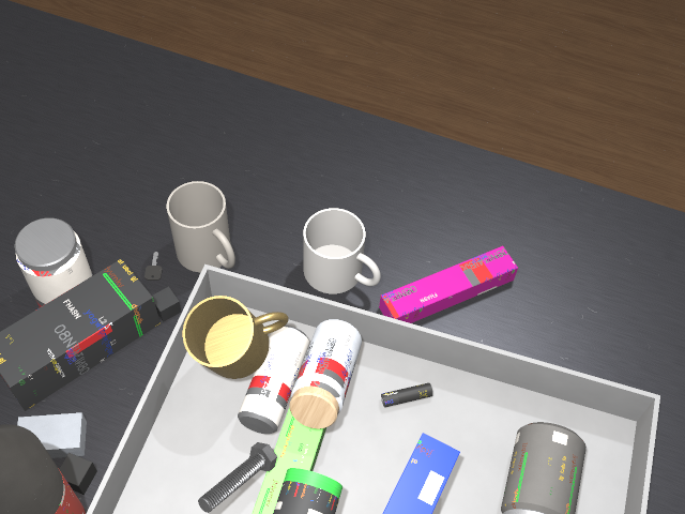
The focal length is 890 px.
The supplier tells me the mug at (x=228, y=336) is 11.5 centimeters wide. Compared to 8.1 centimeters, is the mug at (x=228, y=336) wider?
Yes

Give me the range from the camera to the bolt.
106.3 centimeters

